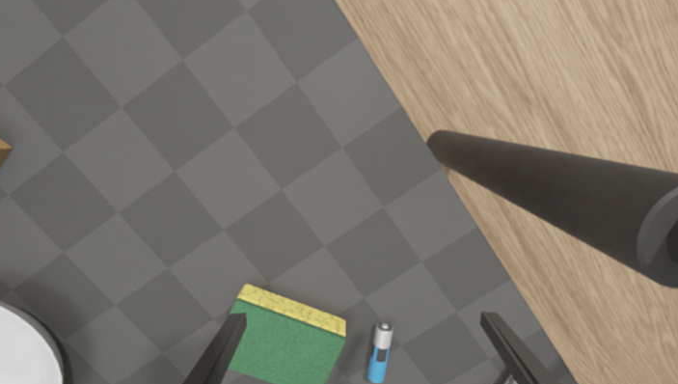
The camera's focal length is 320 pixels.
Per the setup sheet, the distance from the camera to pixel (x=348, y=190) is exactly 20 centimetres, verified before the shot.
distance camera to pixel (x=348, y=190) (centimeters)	20
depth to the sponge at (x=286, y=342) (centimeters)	20.2
